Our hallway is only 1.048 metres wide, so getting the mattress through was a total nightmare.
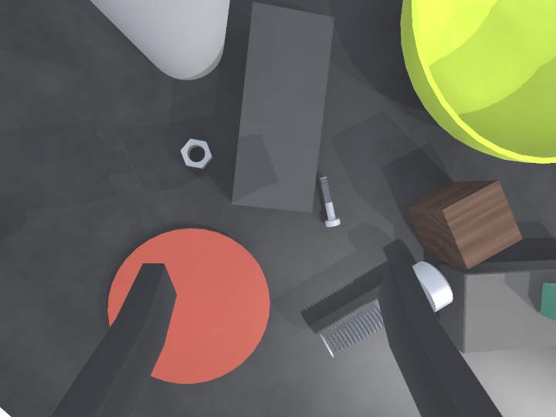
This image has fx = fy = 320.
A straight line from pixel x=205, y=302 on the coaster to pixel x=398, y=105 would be 0.181 metres long.
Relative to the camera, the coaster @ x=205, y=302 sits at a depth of 0.2 metres.
